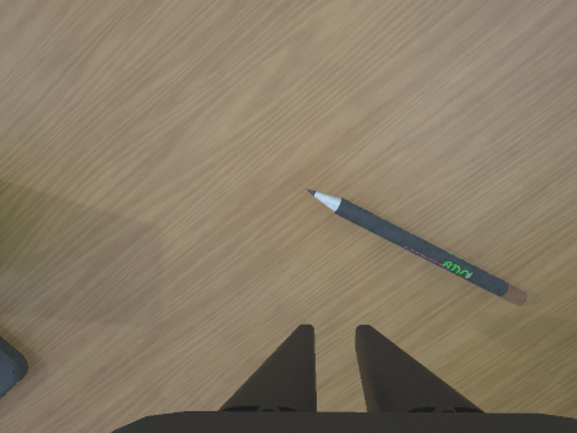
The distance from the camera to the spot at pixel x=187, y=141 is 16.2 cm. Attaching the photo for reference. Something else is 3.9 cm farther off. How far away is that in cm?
20.1 cm
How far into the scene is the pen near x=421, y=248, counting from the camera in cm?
about 15.8 cm
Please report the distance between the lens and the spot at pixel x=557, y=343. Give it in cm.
about 17.4 cm
